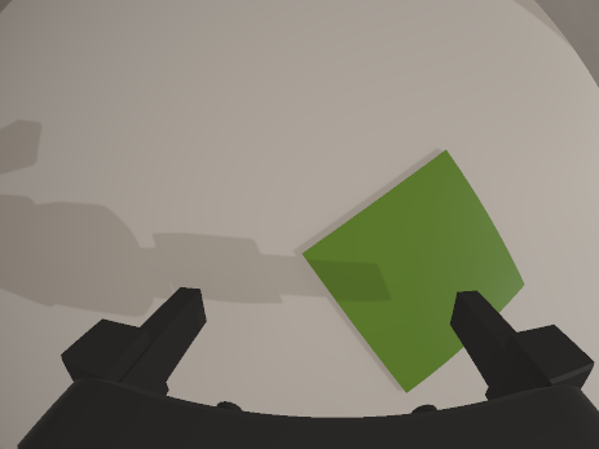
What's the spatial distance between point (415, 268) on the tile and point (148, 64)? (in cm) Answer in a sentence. Going straight from point (415, 268) on the tile to point (148, 64) covers 19.9 cm.
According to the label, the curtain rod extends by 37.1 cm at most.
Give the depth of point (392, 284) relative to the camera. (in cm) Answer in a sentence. The distance between the lens and point (392, 284) is 12.8 cm.
